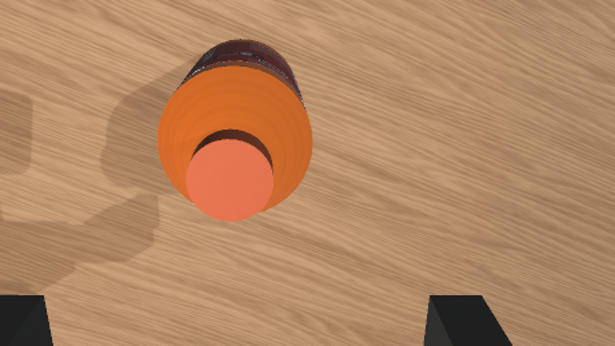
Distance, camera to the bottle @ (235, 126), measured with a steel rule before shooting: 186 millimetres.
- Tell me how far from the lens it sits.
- 186 millimetres
